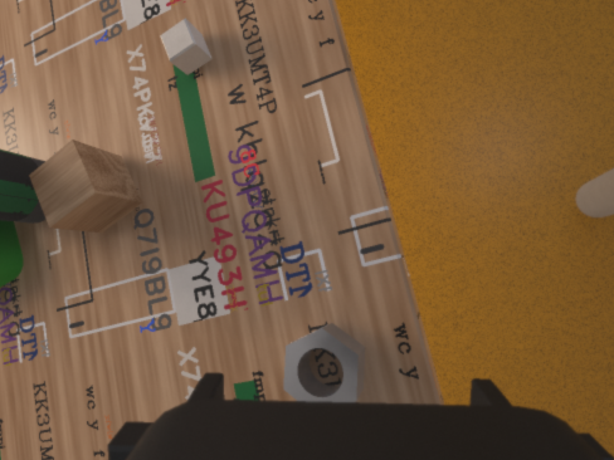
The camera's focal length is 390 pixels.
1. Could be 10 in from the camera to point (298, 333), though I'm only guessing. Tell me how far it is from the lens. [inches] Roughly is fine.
9
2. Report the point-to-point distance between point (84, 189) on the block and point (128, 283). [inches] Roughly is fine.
3
